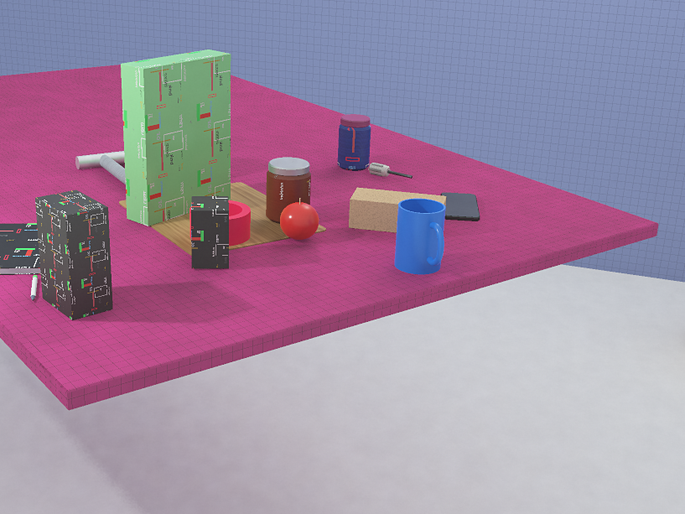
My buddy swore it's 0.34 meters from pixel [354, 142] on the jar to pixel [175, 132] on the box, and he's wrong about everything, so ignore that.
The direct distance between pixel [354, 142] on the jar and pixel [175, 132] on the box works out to 0.47 meters.
